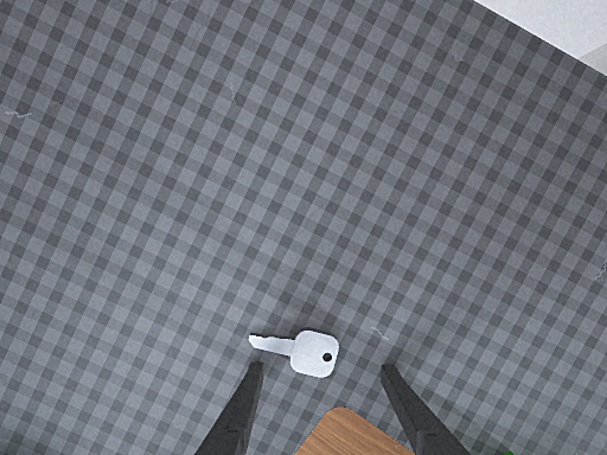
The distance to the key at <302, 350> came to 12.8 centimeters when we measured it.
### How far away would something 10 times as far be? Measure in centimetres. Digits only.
128

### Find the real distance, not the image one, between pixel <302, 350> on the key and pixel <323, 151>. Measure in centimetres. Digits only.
9.4

